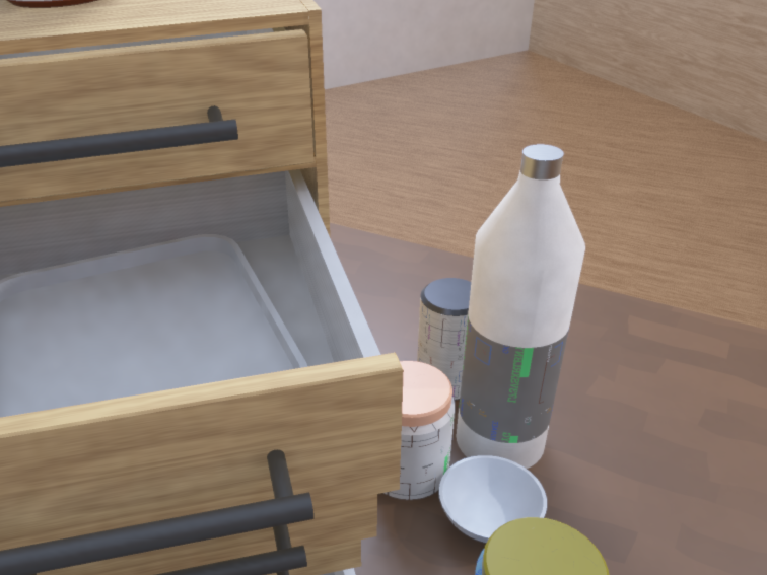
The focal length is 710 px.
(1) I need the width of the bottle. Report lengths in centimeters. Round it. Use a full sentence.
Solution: Width-wise, the bottle comes in at 8cm.
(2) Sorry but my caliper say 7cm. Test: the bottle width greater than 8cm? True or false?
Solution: False
